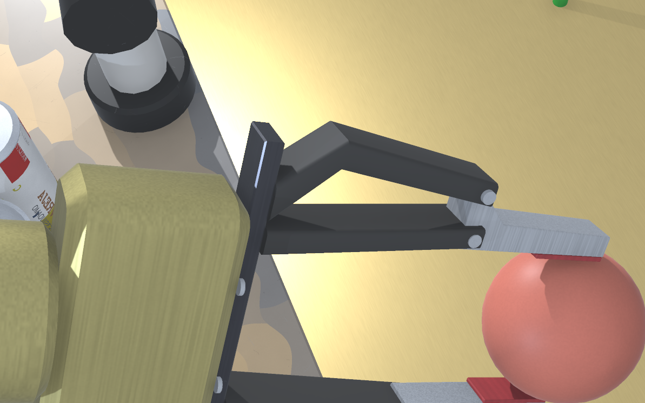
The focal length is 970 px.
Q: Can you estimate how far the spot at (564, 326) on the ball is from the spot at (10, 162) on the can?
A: It's about 50.4 cm.
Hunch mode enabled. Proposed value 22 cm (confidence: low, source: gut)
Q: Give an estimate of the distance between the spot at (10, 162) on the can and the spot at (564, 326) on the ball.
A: Approximately 50.4 cm.
